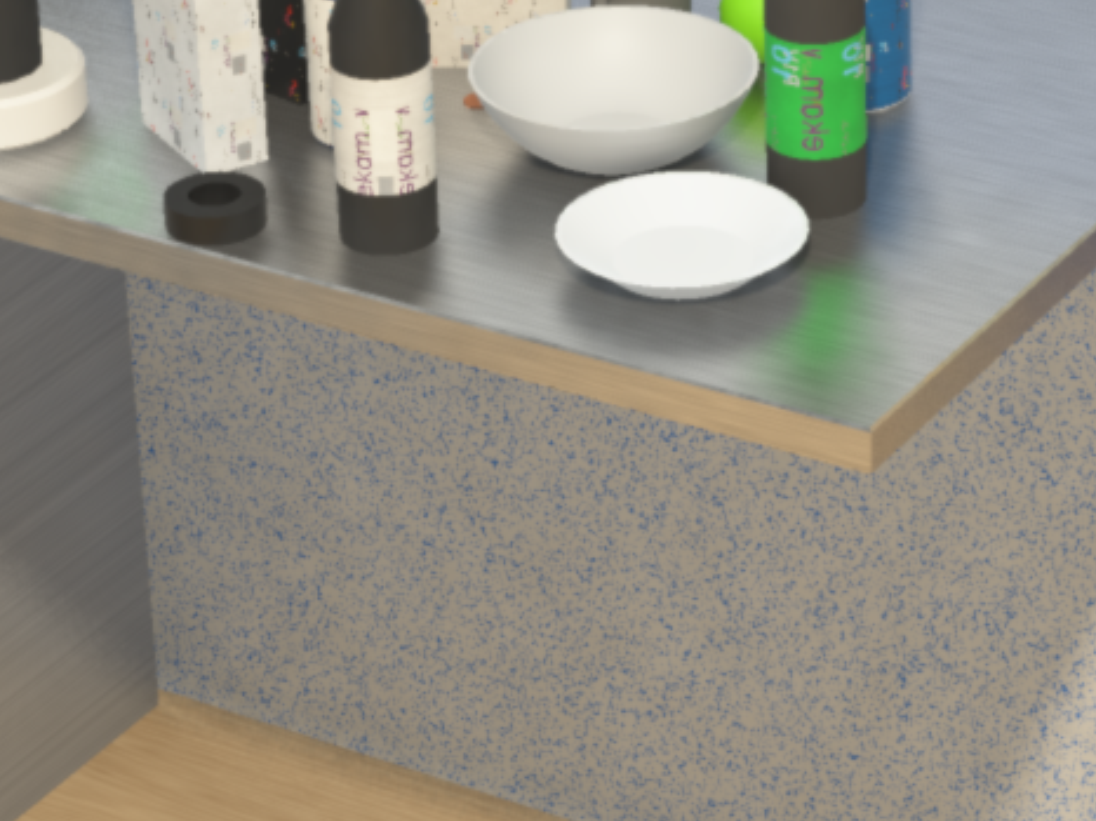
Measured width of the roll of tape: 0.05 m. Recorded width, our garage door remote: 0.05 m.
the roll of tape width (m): 0.05
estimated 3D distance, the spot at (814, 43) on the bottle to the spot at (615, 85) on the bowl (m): 0.19
